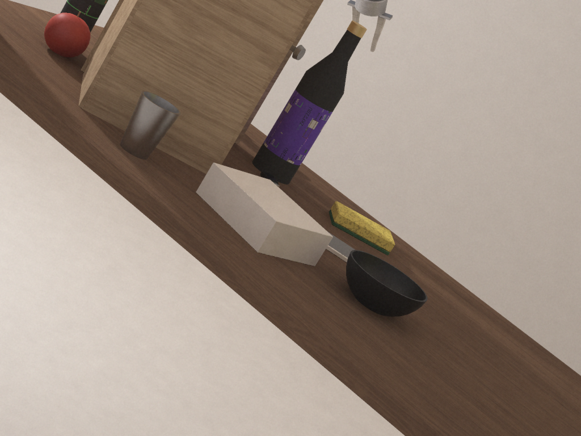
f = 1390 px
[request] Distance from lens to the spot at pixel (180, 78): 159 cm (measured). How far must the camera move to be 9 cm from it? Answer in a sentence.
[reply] Going by the figure you gave, it's 150 cm.
